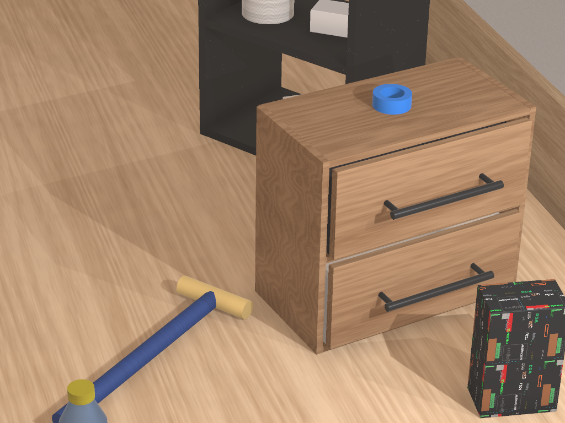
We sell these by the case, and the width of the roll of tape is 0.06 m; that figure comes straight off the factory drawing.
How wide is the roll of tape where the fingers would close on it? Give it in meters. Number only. 0.06
